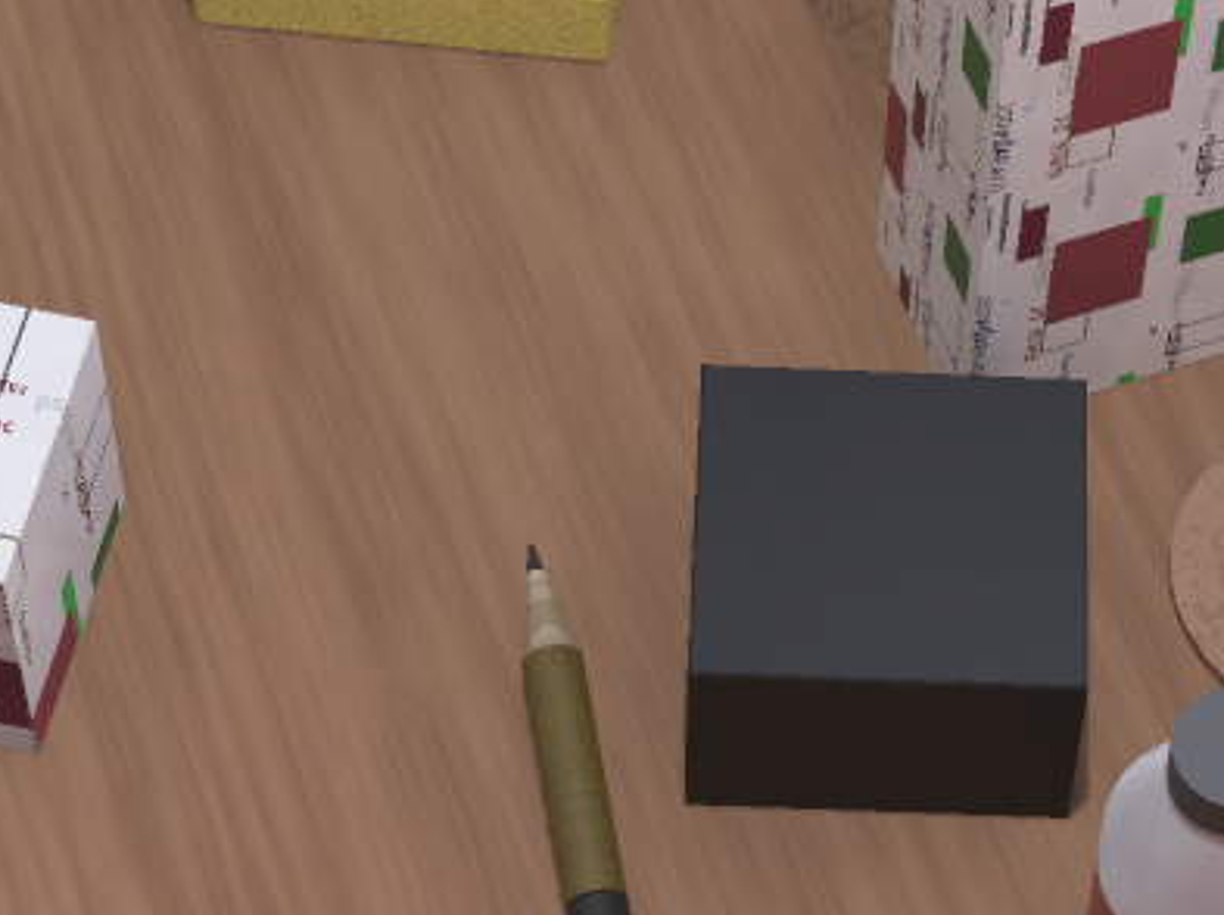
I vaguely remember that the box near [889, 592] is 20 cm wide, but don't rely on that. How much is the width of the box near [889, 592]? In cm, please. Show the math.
Depth ≈ 113.0 cm
Edges: (694, 584), (1086, 599)
Apparent size = √((1086 − 694)² + (599 − 584)²) = 392 px
Focal length ≈ 4830 px
Real size = depth × apparent size ÷ focal length = 113.0 × 392 ÷ 4830 = 9.2 cm
